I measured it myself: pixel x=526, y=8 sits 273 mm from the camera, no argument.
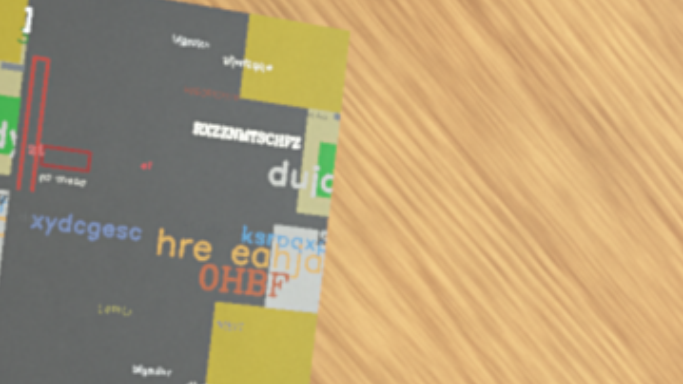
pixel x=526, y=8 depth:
273 mm
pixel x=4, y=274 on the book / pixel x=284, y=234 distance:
69 mm
